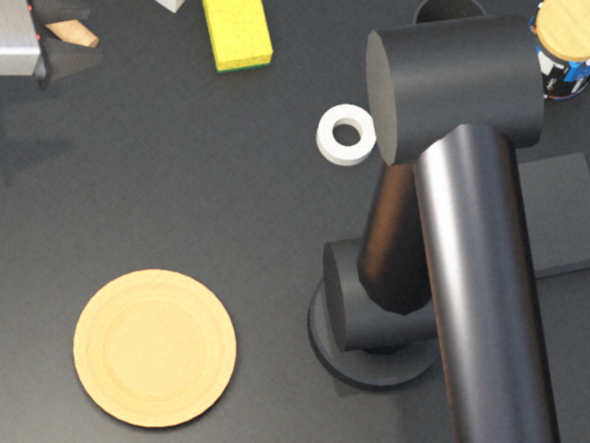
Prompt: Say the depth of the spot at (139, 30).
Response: 2.16 metres

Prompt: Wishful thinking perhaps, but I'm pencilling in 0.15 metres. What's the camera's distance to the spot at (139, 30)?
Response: 2.16 metres

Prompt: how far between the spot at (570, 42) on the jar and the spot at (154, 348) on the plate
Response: 0.51 metres

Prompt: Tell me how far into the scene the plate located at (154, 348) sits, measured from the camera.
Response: 2.05 metres

